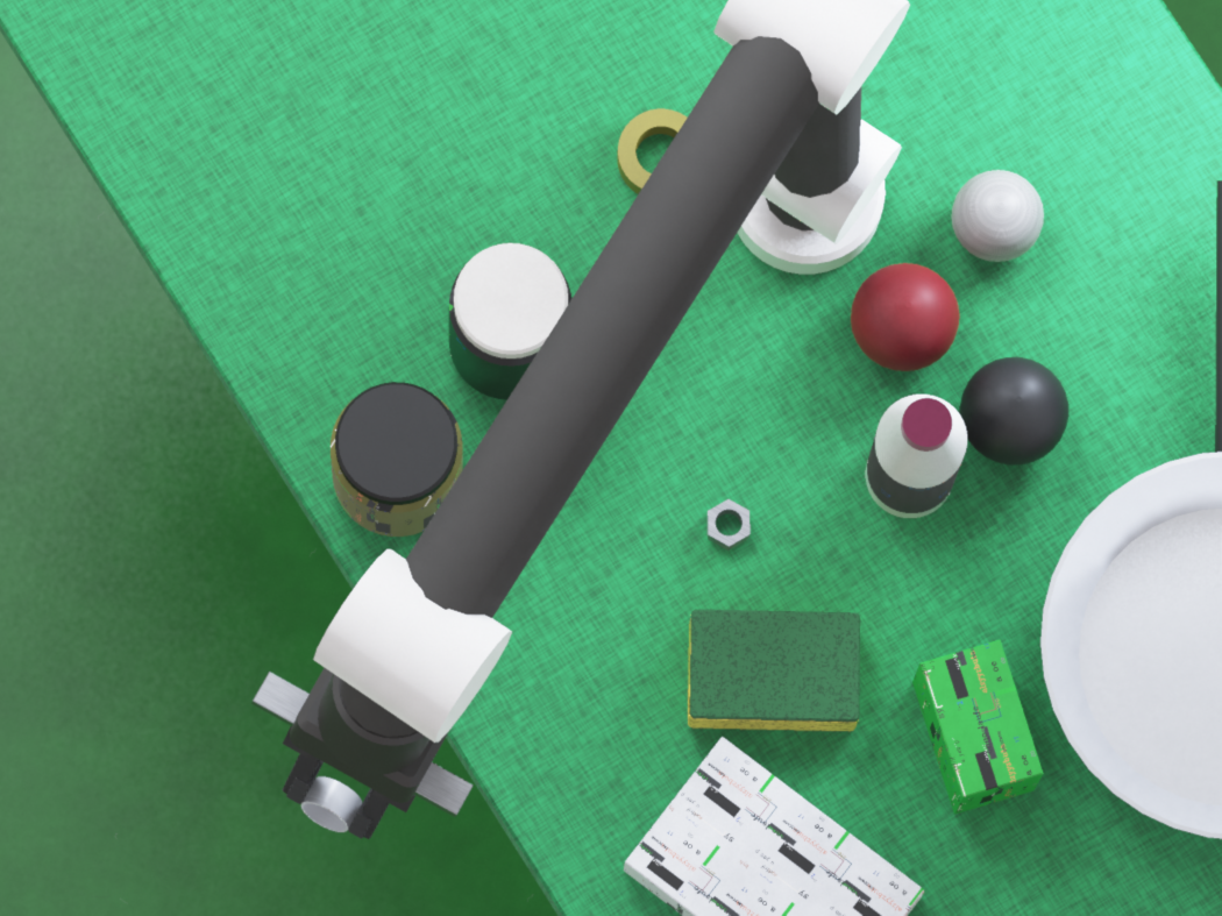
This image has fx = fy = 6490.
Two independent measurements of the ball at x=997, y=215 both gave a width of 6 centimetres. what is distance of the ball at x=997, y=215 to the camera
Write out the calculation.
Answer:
Physical size: about 6.0 cm (as stated)
Edges: (952, 215), (1043, 215)
Size in pixels = 1043 - 952 = 91 px
Distance from the camera = focal length * physical size / size in pixels = 6490 * 6.0 / 91 = 427.9 cm
